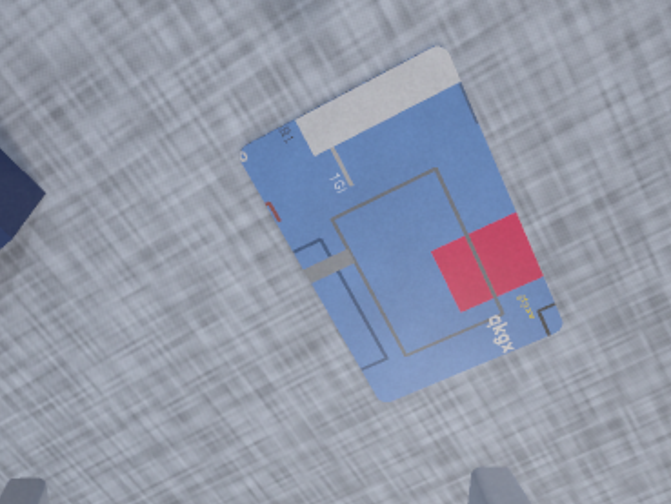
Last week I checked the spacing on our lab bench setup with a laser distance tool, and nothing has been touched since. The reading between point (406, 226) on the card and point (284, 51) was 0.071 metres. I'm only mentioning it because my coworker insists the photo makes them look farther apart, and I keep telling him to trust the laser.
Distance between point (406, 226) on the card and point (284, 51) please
0.071 metres
